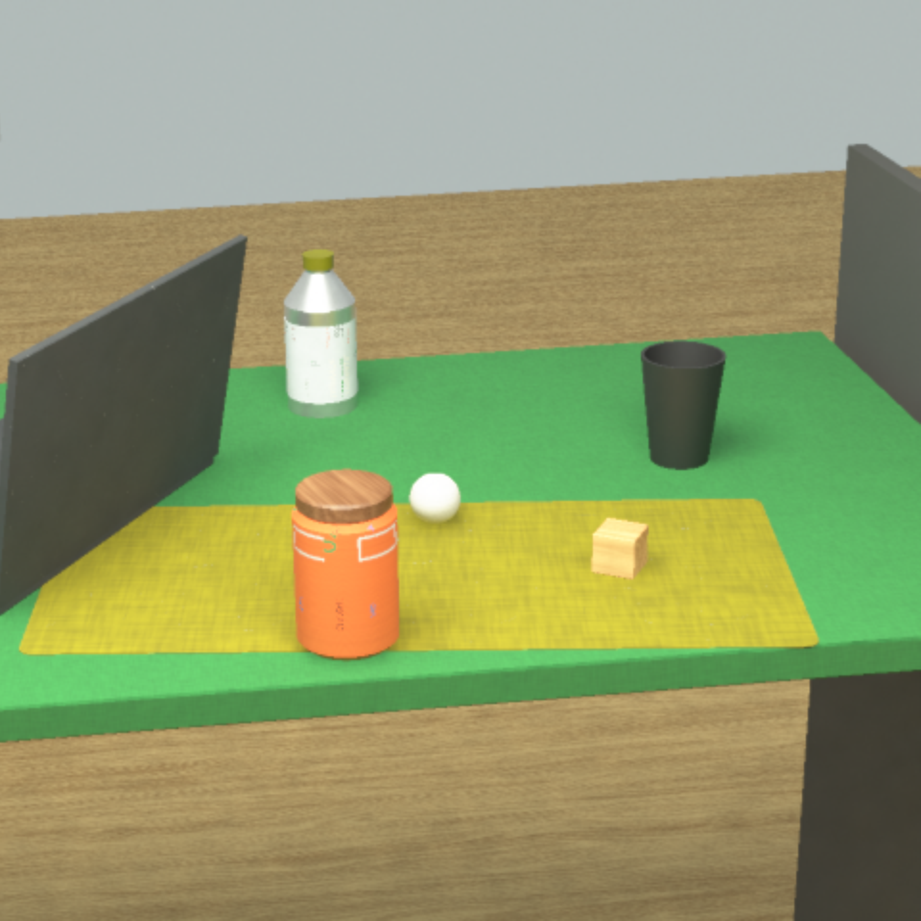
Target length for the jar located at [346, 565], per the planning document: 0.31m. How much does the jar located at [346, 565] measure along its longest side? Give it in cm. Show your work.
Depth: about 148.1 cm
Edges: (342, 470), (349, 658)
Apparent span = sqrt((349 - 342)^2 + (658 - 470)^2) = 188 px
Focal length: about 2010 px
Real span = depth * apparent span / focal length = 148.1 * 188 / 2010 = 13.9 cm
